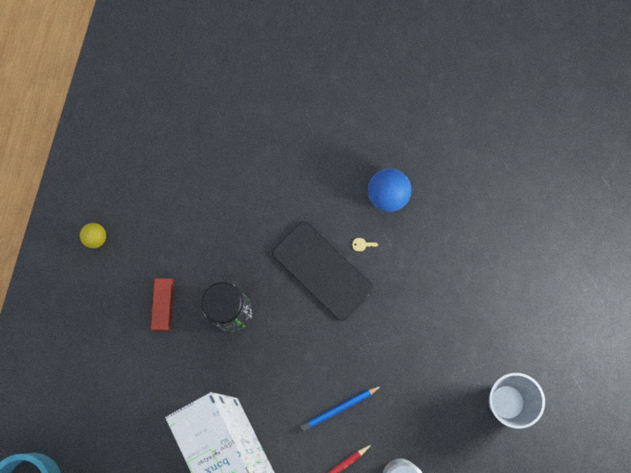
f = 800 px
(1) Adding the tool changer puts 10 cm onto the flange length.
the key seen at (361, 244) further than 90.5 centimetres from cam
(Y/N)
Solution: Y
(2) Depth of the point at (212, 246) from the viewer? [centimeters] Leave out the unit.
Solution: 127.1
